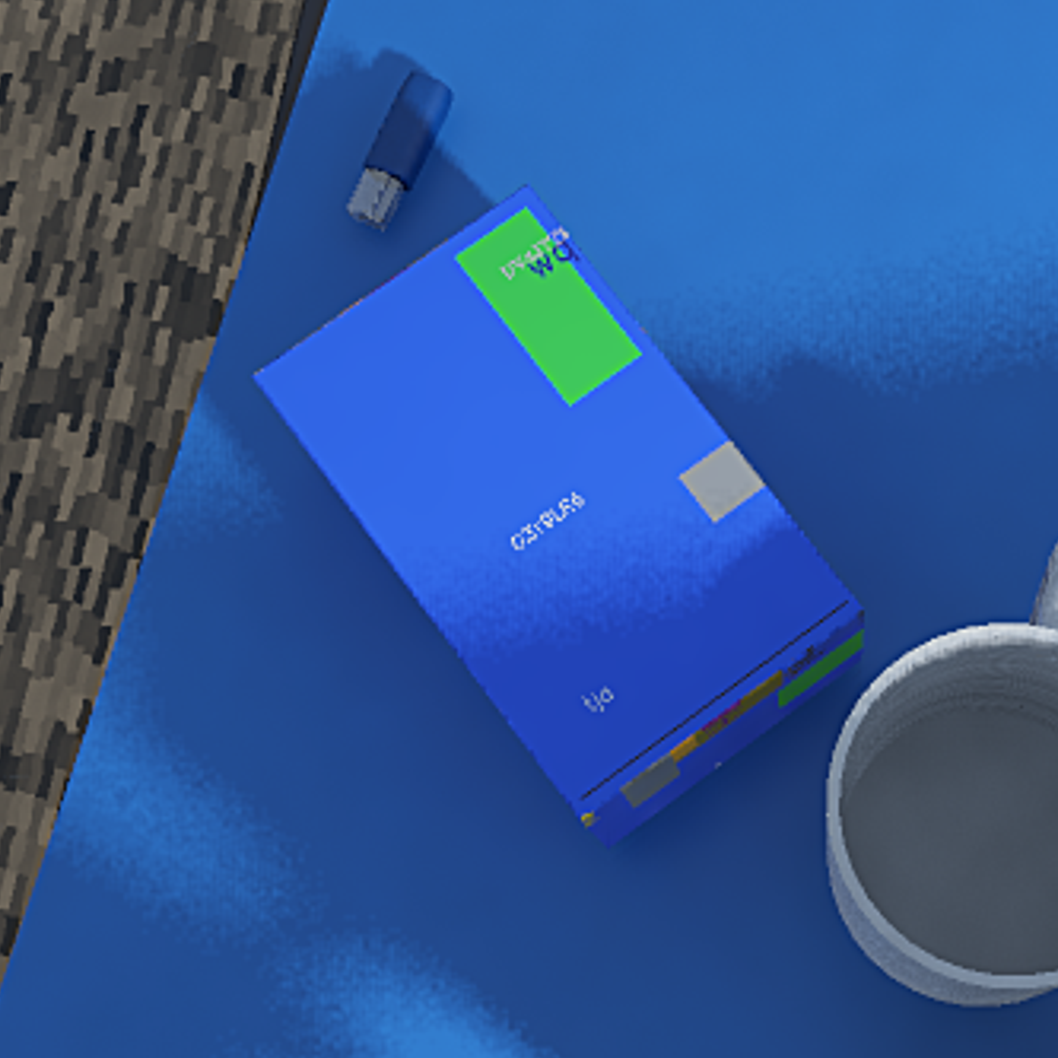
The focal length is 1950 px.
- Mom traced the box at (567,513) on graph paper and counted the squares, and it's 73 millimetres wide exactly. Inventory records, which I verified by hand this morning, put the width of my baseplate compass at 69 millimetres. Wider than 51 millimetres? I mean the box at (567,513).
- Yes.
